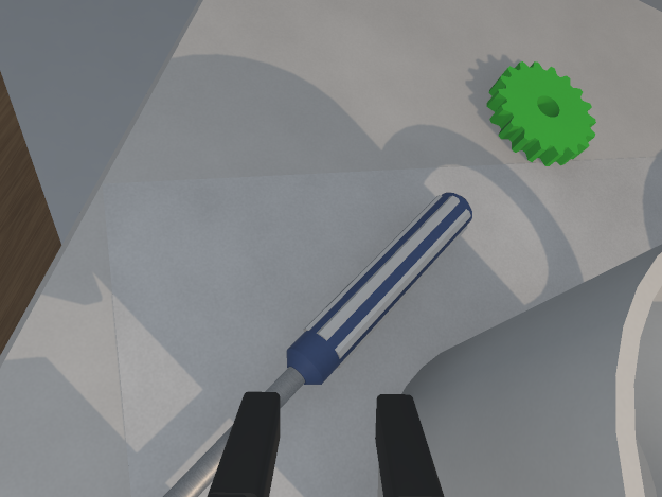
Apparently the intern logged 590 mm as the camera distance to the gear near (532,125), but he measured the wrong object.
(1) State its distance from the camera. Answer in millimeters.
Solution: 203
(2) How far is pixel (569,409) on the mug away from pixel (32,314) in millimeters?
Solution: 123
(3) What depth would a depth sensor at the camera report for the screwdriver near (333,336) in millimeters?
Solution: 143
